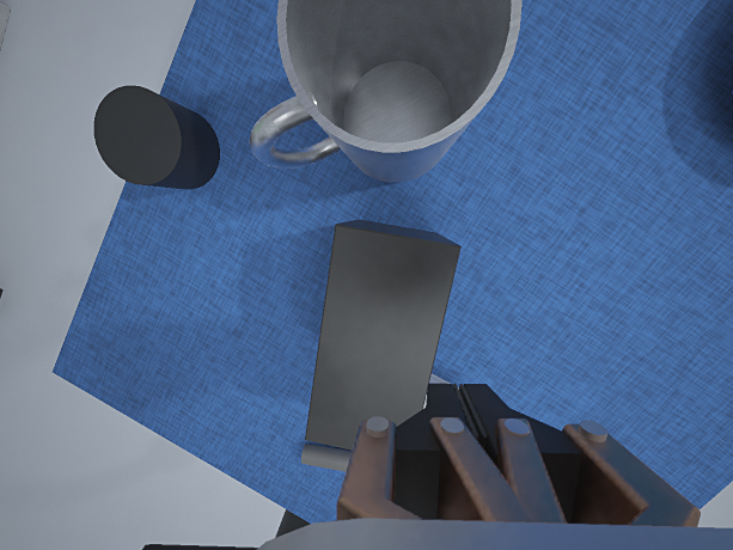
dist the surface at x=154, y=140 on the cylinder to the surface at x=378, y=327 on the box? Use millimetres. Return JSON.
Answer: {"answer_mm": 170}
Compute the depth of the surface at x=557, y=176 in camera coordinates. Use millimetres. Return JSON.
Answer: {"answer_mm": 206}
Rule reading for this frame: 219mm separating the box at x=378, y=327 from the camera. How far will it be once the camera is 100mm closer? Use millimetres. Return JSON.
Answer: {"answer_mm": 119}
